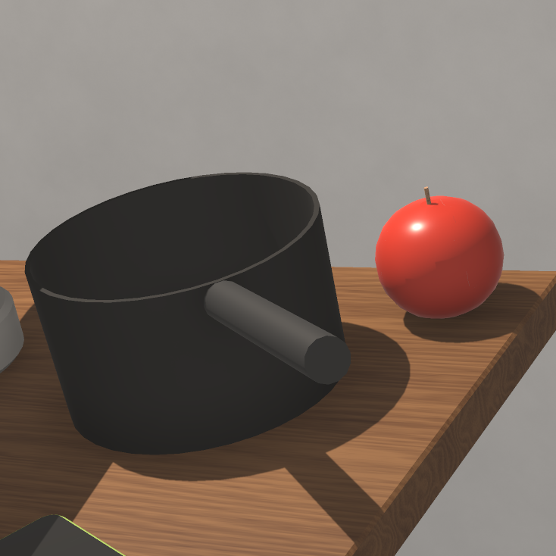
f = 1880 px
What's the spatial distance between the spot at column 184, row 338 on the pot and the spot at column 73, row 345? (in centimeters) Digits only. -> 6.8
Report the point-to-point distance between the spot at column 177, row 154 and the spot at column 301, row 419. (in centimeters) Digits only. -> 37.4
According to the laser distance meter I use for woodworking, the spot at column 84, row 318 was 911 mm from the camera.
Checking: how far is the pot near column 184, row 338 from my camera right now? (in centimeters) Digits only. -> 90.2
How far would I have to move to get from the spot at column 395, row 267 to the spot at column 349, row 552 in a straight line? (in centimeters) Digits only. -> 20.7
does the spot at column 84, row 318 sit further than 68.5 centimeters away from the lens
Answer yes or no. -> Yes
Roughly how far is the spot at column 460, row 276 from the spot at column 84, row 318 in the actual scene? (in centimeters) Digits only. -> 19.9
